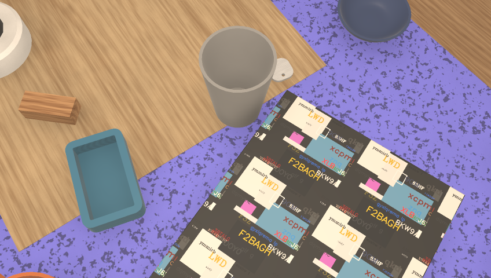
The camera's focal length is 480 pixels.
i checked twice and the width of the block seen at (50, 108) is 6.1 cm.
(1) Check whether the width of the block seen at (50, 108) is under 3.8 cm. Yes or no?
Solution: no
